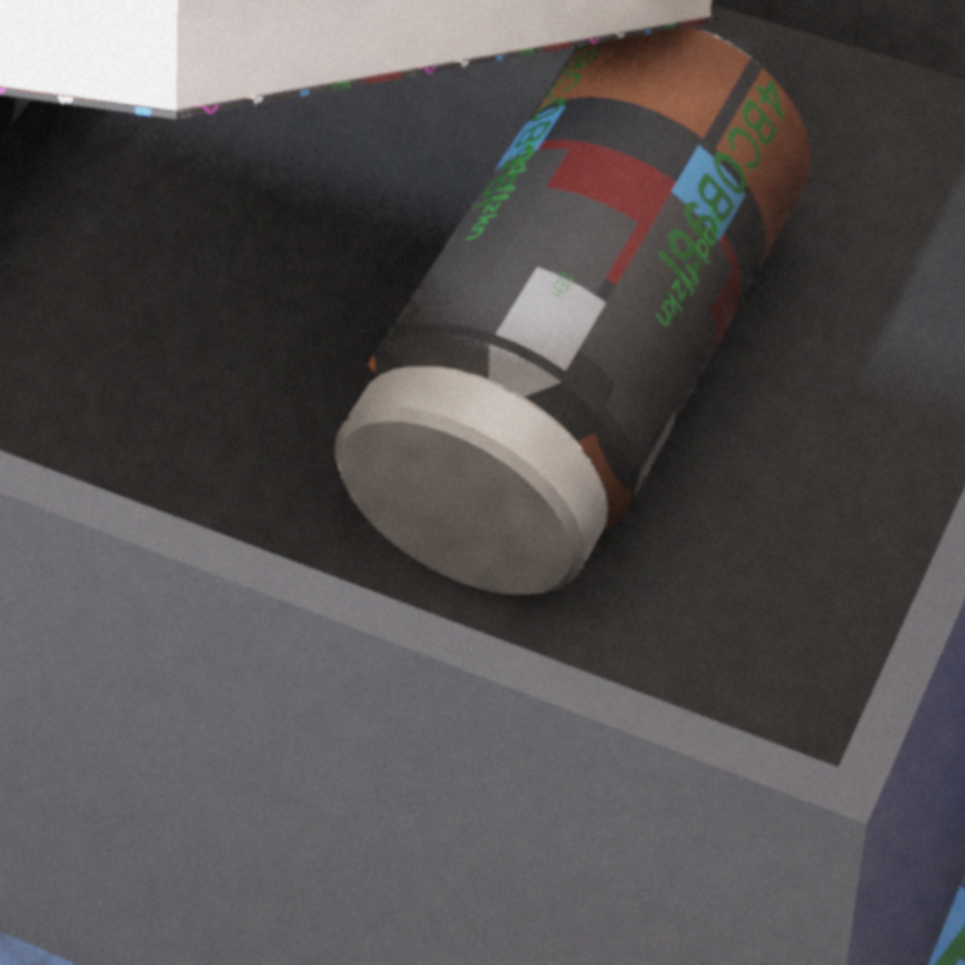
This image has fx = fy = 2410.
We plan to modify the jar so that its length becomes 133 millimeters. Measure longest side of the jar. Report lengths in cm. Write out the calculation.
Depth ≈ 51.4 cm
Opposite edges: (427, 564), (719, 38)
Apparent size = √((719 − 427)² + (564 − 38)²) = 602 px
Physical size = depth × apparent size ÷ focal length = 51.4 × 602 ÷ 2410 = 12.8 cm
